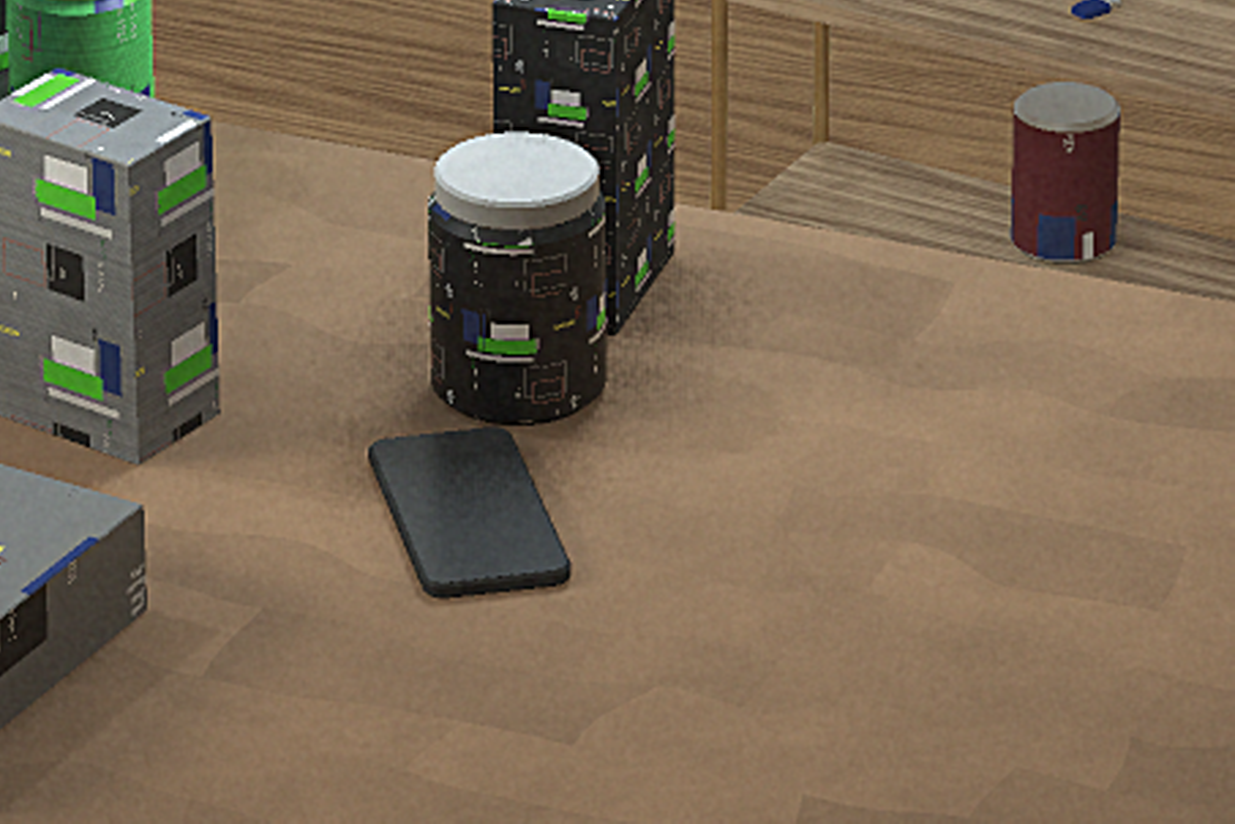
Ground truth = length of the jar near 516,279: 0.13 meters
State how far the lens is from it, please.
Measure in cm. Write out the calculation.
Actual size: about 13.0 cm (your figure)
Edges: (516, 135), (516, 424)
Size in pixels = 424 - 135 = 289 px
Focal length: about 7240 px
Depth = focal length * actual size / size in pixels = 7240 * 13.0 / 289 = 325.7 cm
